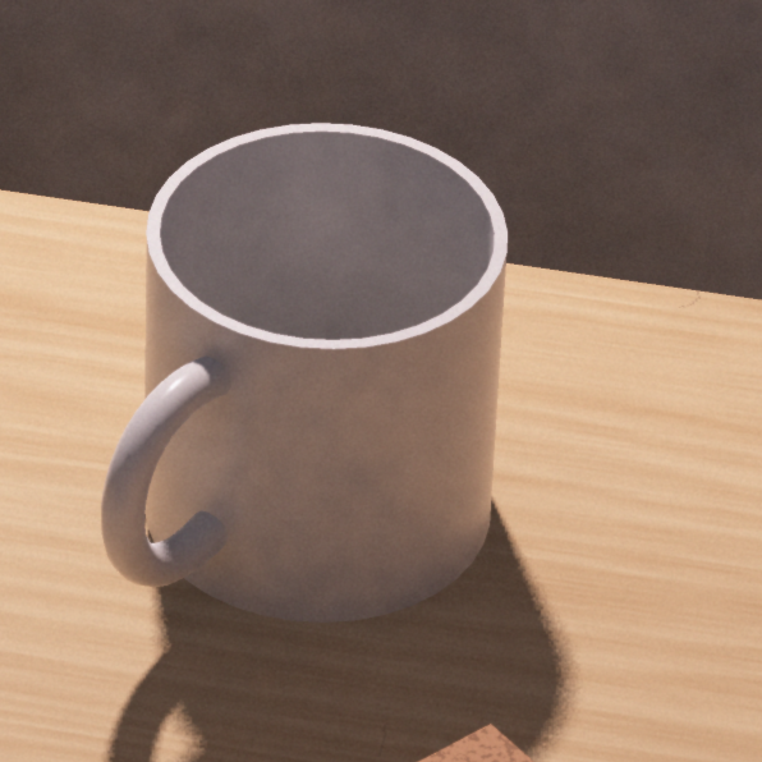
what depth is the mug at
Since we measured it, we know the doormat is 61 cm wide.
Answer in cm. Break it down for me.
Real size ≈ 8.1 cm
Opposite edges: (146, 343), (496, 401)
Apparent size = √((496 - 146)² + (401 - 343)²) = 355 px
Focal length ≈ 5540 px
Distance from the camera = focal length · real size / apparent size = 5540 · 8.1 / 355 = 126.4 cm
